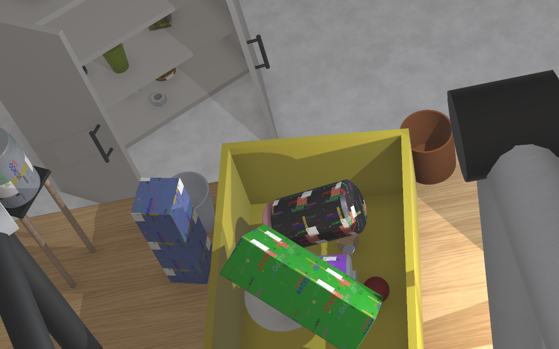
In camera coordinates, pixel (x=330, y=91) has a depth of 276 centimeters.
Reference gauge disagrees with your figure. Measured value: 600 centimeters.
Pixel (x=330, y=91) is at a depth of 600 centimeters.
